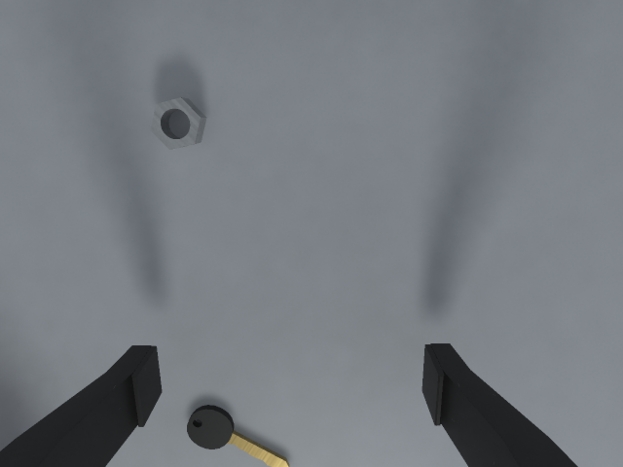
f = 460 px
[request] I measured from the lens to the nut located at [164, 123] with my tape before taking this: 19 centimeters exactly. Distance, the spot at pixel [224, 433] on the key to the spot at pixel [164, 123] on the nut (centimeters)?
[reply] 15.1 centimeters
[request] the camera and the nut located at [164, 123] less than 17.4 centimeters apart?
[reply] No
